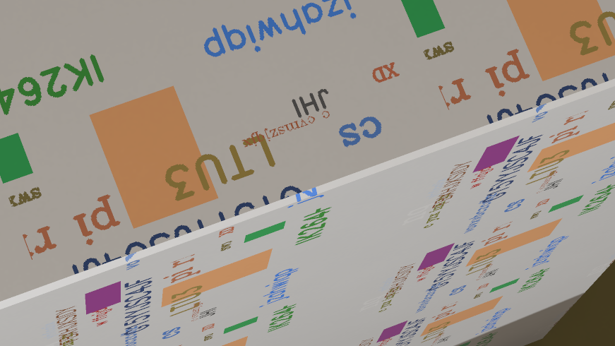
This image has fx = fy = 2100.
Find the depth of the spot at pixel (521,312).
0.451 metres

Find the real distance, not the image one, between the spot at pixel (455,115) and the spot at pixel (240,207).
0.032 metres

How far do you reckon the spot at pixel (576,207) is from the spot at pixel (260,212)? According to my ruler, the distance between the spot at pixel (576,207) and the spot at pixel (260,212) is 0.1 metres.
0.1 metres

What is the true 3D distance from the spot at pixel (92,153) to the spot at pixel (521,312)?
0.196 metres

